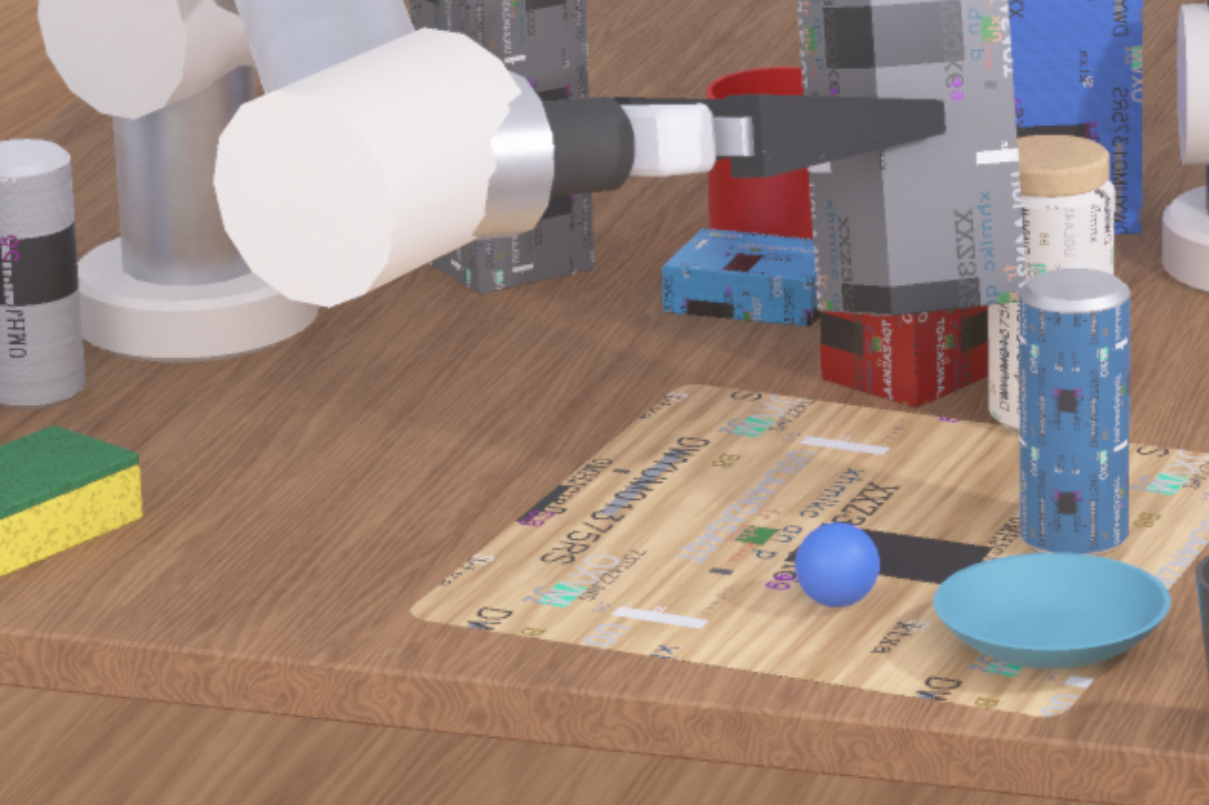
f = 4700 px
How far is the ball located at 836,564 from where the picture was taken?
220 cm.

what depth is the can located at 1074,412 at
224 cm.

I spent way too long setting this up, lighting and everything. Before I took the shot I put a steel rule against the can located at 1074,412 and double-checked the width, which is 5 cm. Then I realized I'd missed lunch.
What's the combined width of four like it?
20 cm.

